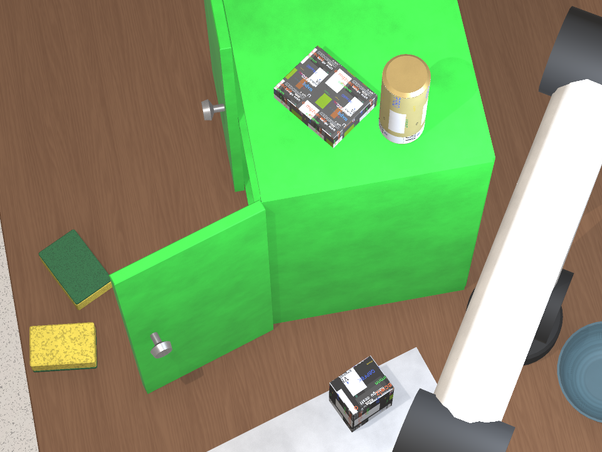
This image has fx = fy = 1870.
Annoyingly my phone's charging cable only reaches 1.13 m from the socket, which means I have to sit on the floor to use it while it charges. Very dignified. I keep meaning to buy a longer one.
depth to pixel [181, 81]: 2.68 m
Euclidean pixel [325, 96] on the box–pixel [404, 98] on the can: 0.14 m
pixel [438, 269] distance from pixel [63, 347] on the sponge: 0.51 m
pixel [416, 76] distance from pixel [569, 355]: 0.62 m
